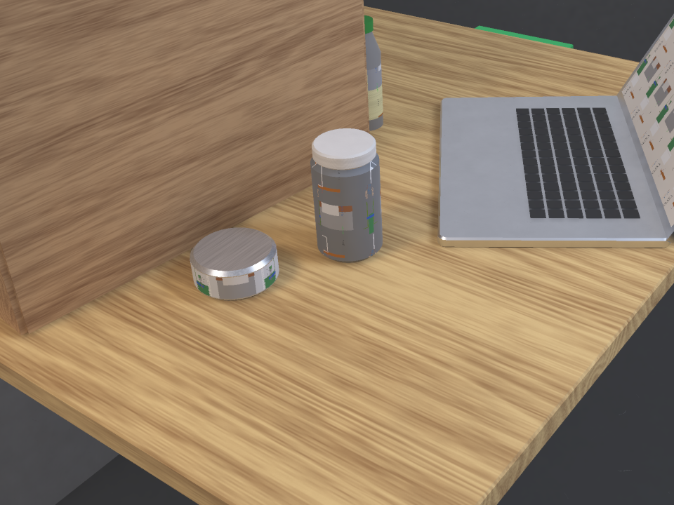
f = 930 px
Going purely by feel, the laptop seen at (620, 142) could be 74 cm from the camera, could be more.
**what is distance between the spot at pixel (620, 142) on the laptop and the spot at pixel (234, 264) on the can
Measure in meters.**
~0.498 m

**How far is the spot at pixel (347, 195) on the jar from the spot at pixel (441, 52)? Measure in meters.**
~0.57 m

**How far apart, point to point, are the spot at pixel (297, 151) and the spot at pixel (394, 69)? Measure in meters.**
~0.365 m

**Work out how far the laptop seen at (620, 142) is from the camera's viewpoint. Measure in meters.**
~1.097 m

